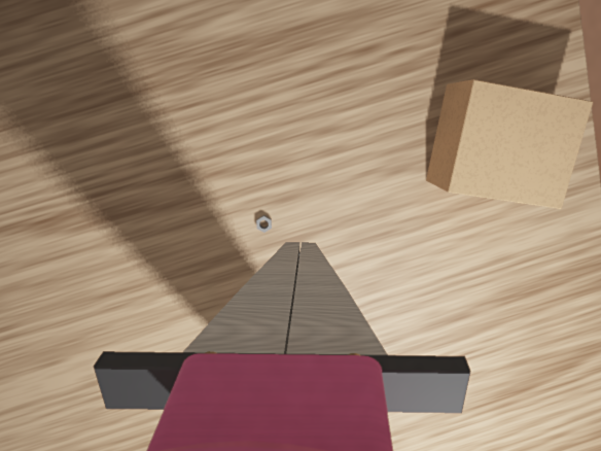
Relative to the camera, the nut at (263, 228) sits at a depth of 19 inches.
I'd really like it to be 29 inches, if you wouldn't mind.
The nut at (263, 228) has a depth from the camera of 19 inches.
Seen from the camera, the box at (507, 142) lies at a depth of 15 inches.
